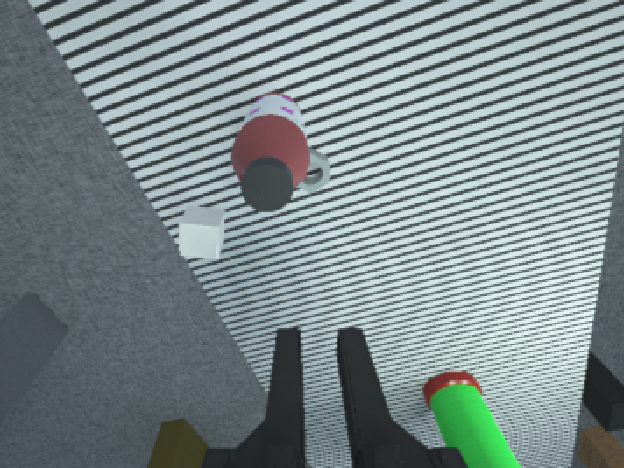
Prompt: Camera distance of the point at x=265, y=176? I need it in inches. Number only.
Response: 6.9

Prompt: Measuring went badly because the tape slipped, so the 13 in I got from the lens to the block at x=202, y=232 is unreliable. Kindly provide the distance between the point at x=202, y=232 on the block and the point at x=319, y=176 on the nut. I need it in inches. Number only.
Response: 5.4

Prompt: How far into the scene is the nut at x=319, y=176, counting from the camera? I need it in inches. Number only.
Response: 13.5

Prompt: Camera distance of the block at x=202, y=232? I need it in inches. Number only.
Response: 13.1

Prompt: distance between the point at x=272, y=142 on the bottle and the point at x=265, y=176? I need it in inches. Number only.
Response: 1.2

